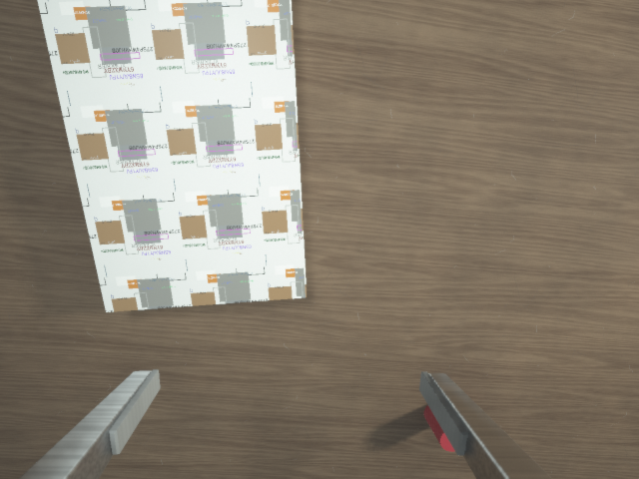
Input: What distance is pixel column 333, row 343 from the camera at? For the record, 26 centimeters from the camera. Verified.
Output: 26 centimeters
